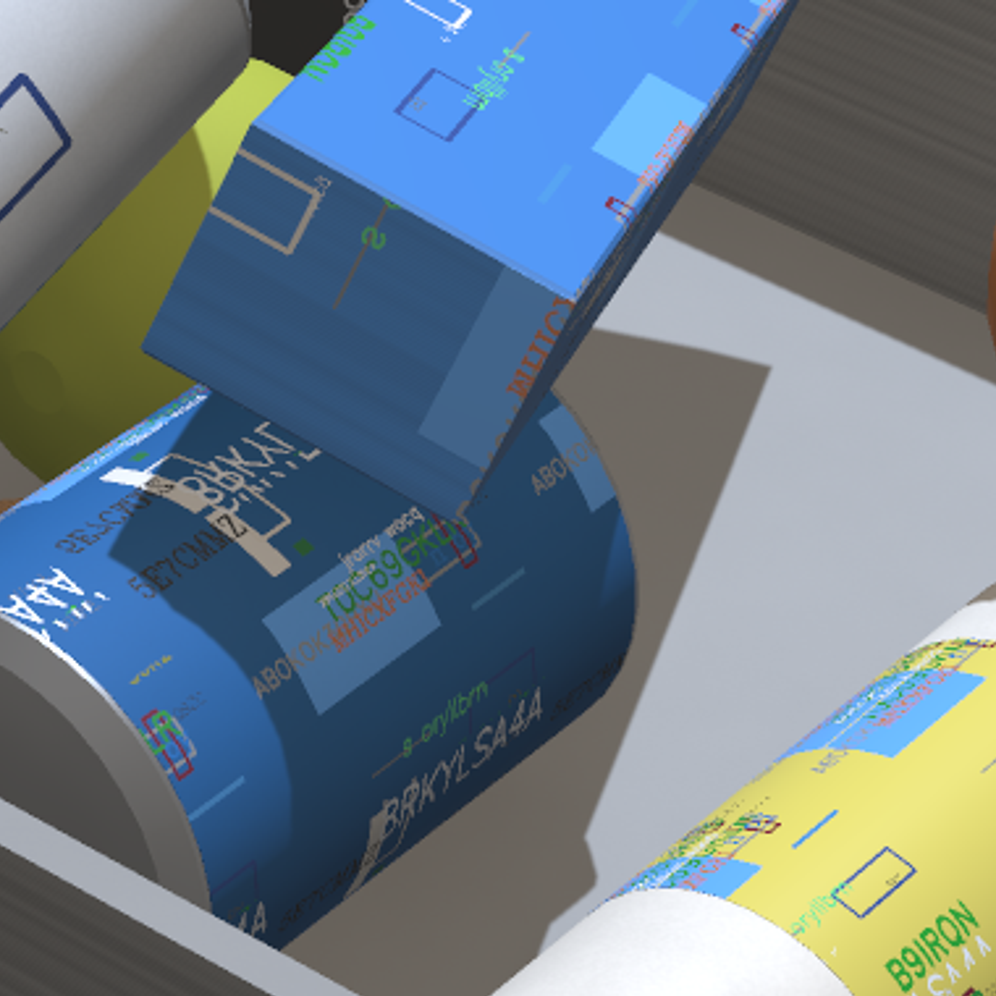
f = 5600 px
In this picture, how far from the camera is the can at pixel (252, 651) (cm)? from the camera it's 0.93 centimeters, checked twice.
I think there's been a mix-up: it looks like 77.3 centimeters, not 0.93 centimeters.
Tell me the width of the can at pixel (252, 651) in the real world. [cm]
7.3 centimeters
